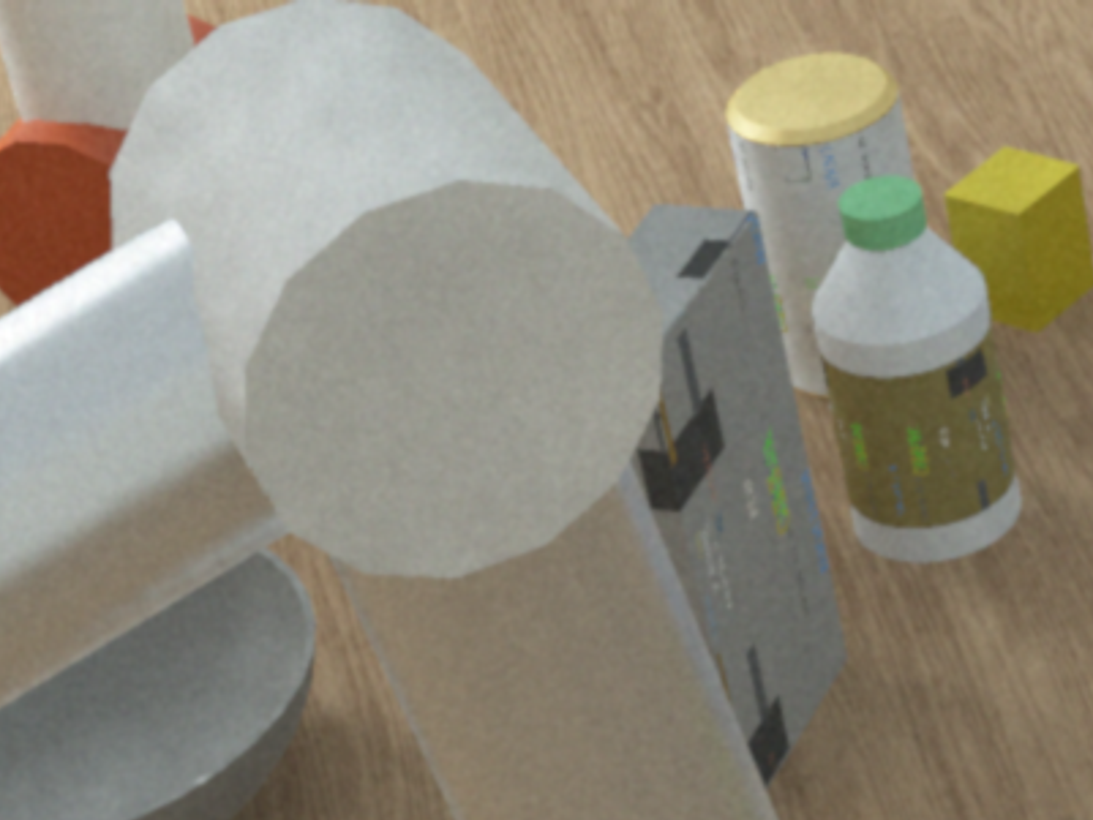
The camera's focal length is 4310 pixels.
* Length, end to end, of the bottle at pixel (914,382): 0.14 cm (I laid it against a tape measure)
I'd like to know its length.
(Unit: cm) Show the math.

0.14 cm can't be right, so I'll go by the picture.
Distance ≈ 155.9 cm
Edge pixels: (875, 177), (947, 557)
Apparent size = √((947 - 875)² + (557 - 177)²) = 387 px
Actual size = distance × apparent size / focal length = 155.9 × 387 / 4310 = 14.0 cm
